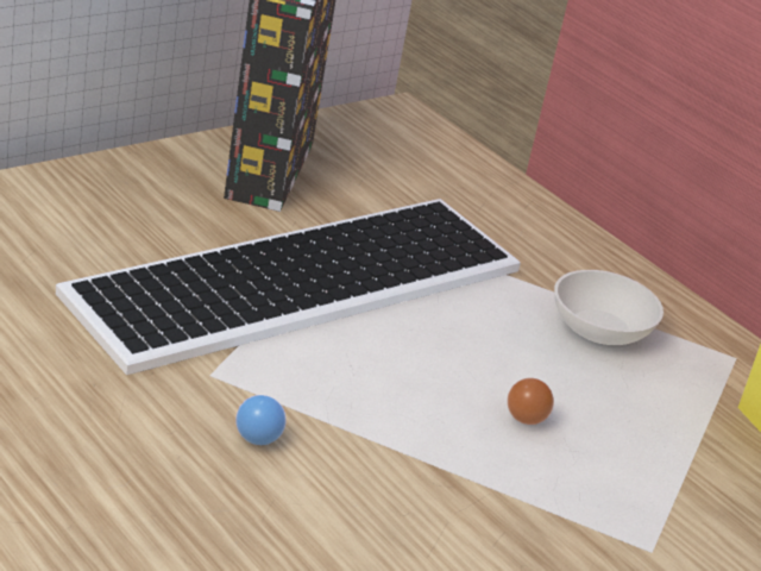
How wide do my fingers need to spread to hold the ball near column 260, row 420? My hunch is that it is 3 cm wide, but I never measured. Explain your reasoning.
Distance ~ 125.2 cm
Edge pixels: (236, 419), (285, 419)
Size in the image = 285 - 236 = 49 px
Focal length ~ 1590 px
Actual size = distance * size in the image / focal length = 125.2 * 49 / 1590 = 3.9 cm
